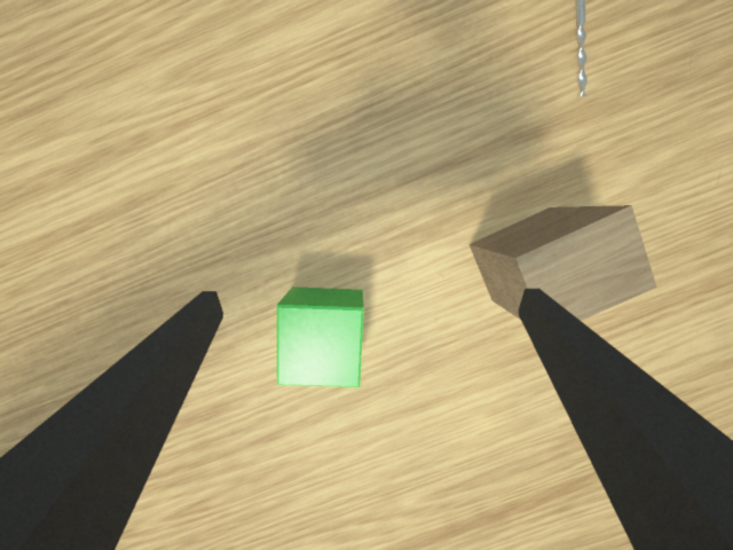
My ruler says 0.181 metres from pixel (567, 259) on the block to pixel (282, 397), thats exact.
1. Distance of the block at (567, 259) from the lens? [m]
0.144 metres from the camera.
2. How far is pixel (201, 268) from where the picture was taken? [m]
The camera is 0.202 metres from pixel (201, 268).
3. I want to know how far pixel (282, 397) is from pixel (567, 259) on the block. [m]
It's 0.181 metres.
